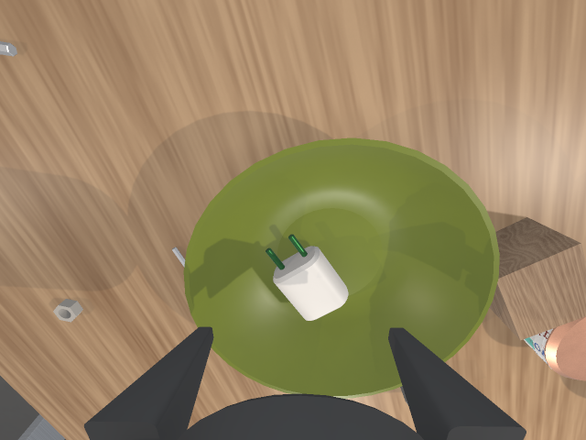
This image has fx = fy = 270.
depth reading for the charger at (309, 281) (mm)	178
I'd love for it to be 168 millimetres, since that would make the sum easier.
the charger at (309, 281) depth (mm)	178
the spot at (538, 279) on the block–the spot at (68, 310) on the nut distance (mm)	343
